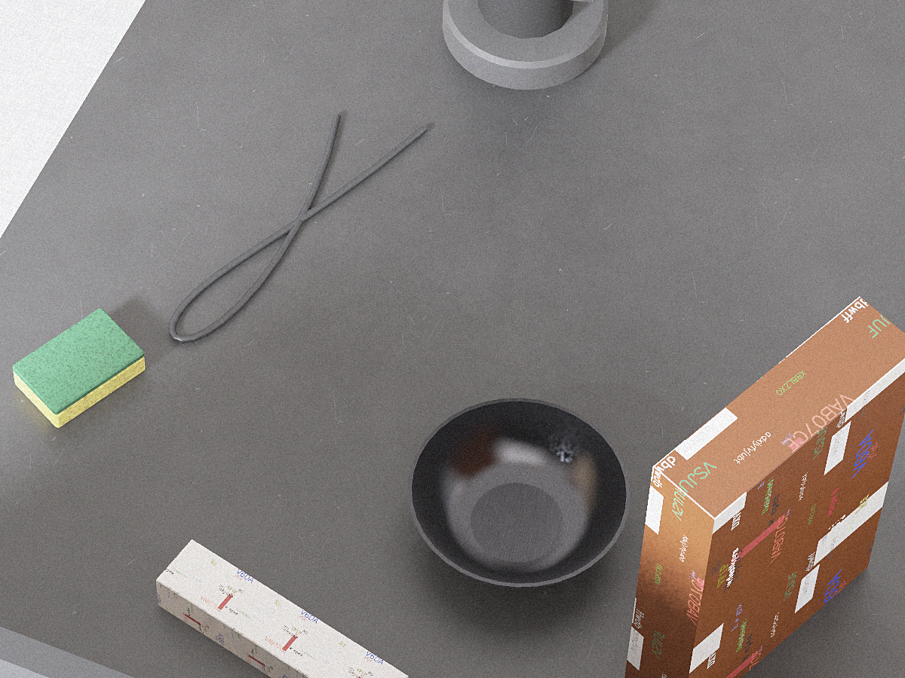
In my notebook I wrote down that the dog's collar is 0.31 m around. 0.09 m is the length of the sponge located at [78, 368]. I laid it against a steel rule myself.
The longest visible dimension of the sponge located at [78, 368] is 0.09 m.
